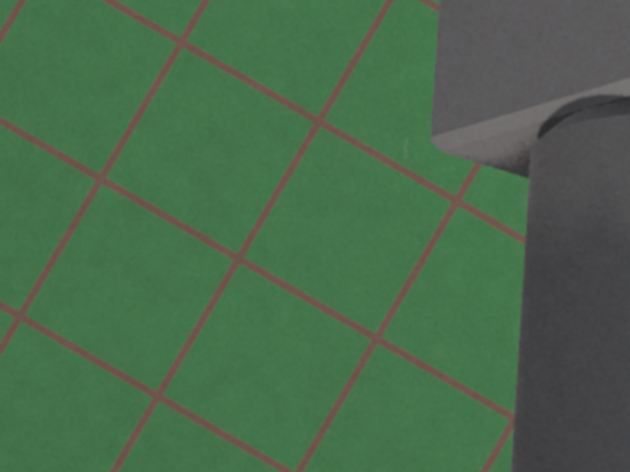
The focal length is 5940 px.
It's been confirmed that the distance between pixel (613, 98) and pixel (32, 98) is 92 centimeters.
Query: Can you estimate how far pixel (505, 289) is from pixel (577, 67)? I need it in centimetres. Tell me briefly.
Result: 91 centimeters
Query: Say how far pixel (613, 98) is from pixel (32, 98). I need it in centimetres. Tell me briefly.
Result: Straight line: 92 centimeters.
